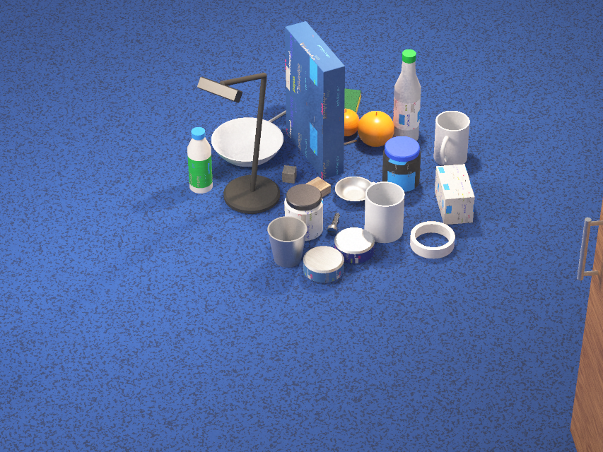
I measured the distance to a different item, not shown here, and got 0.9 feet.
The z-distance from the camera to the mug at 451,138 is 12.5 feet.
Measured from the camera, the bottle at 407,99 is 12.6 feet away.
